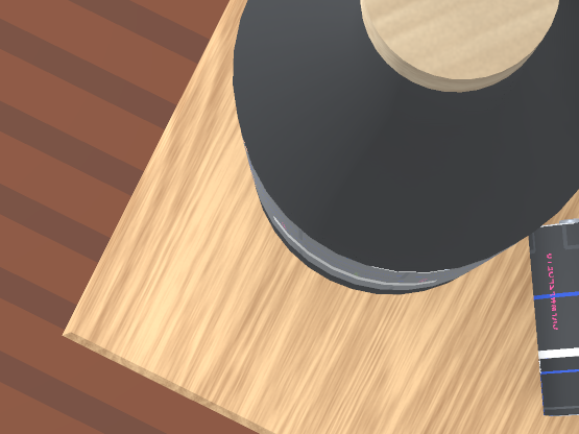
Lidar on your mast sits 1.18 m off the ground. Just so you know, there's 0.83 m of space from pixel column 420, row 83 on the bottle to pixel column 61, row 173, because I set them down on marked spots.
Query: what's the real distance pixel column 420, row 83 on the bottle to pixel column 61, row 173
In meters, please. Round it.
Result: 0.83 m
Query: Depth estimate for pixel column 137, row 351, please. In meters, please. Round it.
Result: That's 0.57 m.
